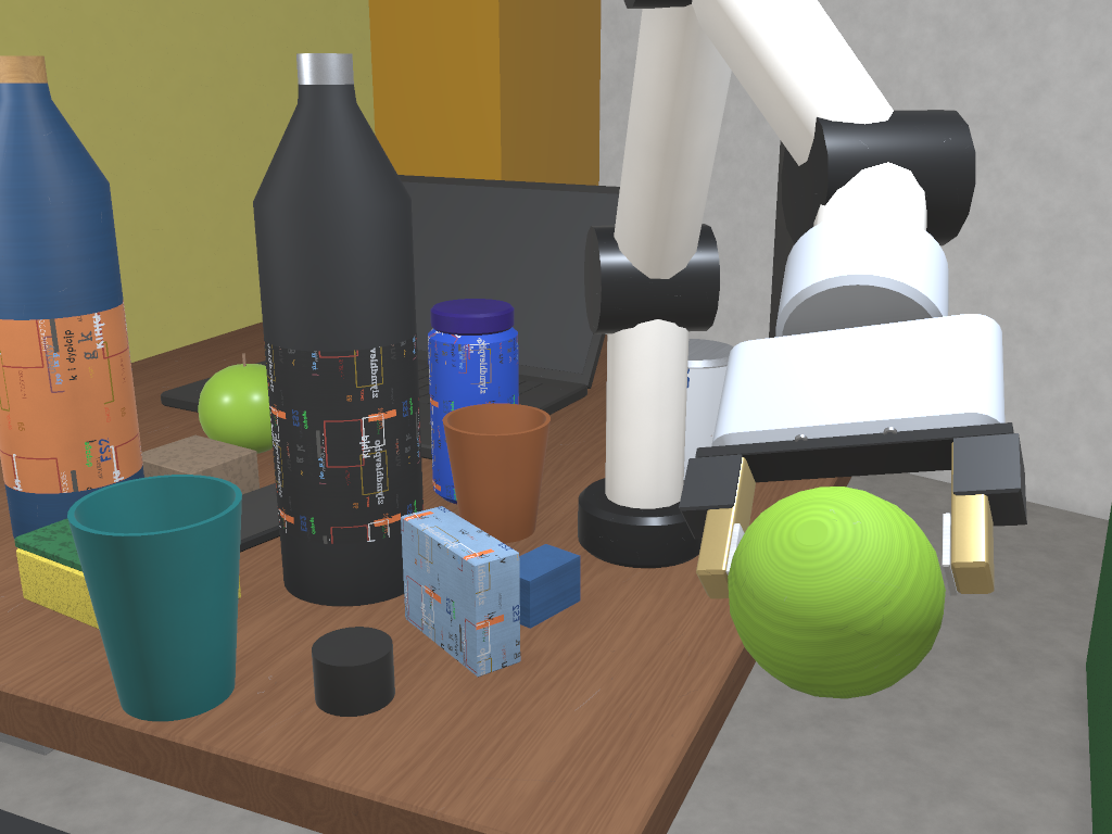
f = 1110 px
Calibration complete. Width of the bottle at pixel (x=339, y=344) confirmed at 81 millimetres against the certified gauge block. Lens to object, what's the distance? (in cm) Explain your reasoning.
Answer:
Real size ≈ 8.1 cm (as stated)
Endpoints: (264, 333), (415, 325)
Size in pixels = √((415 − 264)² + (333 − 325)²) = 151 px
Depth = focal length × real size ÷ size in pixels = 1110 × 8.1 ÷ 151 = 59.5 cm
